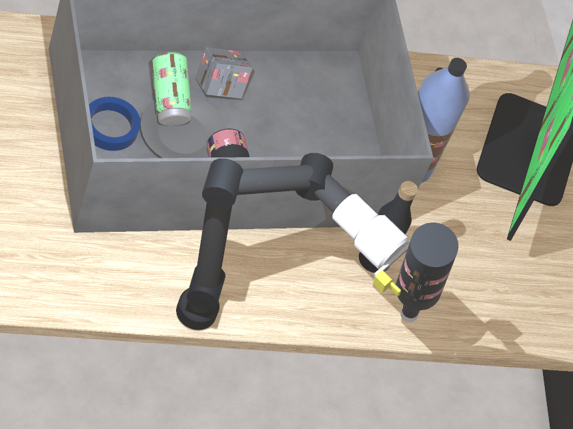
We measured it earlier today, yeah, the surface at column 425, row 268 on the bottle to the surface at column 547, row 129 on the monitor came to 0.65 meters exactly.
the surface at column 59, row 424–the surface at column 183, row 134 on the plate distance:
0.9 meters
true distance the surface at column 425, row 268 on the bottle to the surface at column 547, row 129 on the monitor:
0.65 meters
